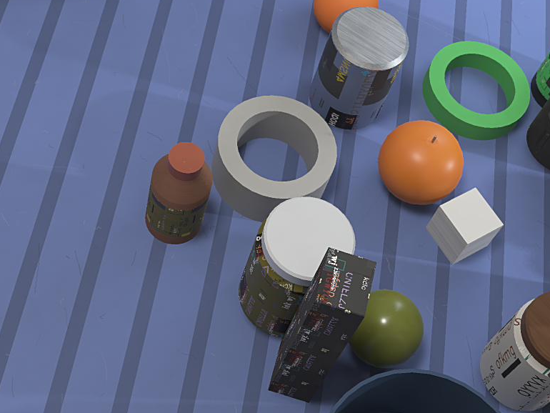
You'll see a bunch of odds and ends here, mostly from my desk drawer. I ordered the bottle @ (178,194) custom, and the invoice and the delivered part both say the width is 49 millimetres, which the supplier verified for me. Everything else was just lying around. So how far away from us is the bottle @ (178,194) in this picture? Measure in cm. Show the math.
Real size = 4.9 cm (as stated)
Edge pixels: (150, 185), (207, 200)
Size in the image = sqrt((207 - 150)^2 + (200 - 185)^2) = 59 px
Focal length ≈ 1040 px
Depth = focal length * real size / size in the image = 1040 * 4.9 / 59 = 86.4 cm
